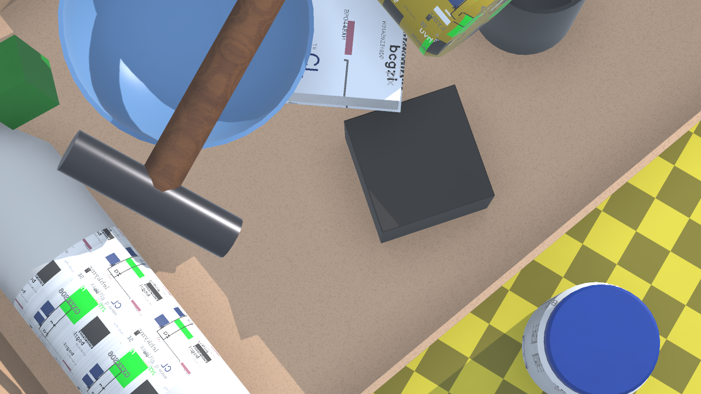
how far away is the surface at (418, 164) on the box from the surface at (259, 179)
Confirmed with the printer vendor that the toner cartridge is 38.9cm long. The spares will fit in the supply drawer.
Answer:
12.8cm
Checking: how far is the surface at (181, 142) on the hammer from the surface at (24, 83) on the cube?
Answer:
15.7cm
